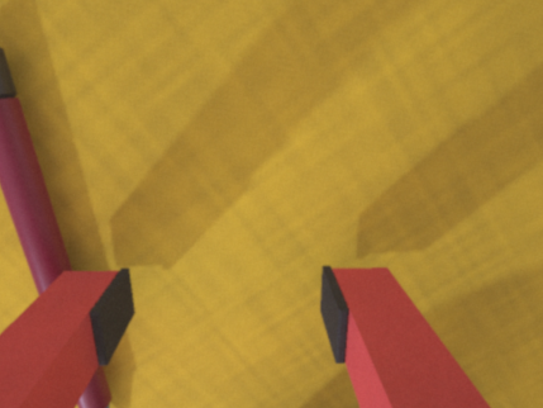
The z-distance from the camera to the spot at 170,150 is 9 cm.
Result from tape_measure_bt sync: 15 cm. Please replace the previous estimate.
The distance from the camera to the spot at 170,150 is 15 cm.
